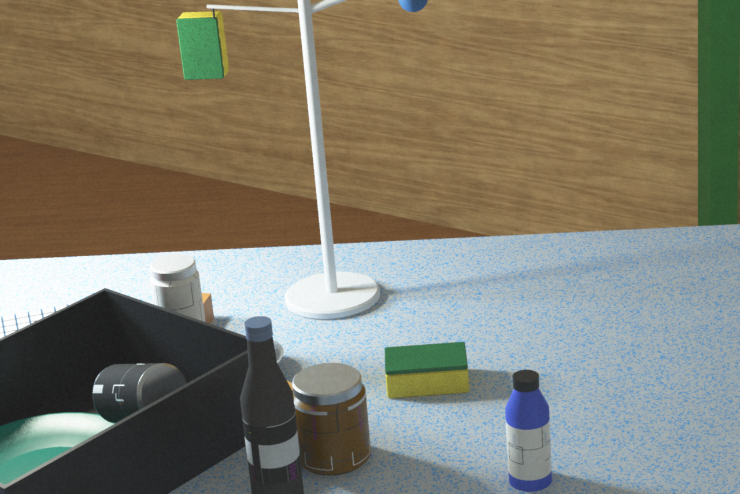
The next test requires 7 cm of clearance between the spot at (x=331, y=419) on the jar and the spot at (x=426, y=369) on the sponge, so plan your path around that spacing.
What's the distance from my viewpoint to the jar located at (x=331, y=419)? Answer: 195 cm
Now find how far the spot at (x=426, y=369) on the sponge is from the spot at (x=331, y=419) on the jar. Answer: 22 cm
